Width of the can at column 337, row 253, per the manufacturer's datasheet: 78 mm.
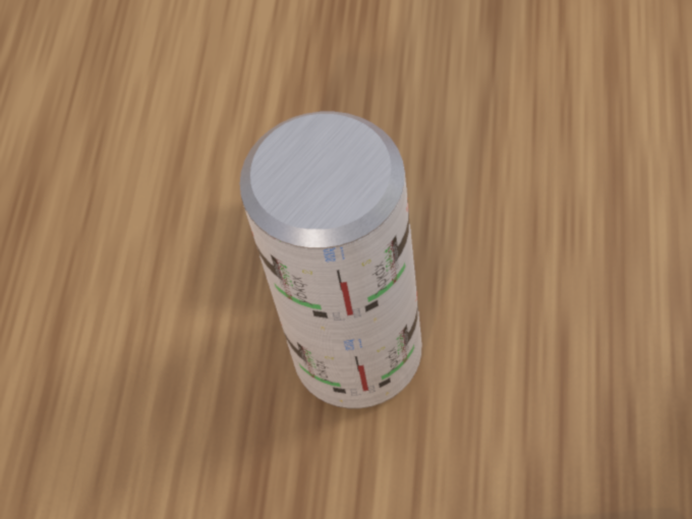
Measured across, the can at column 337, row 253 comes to 78 mm.
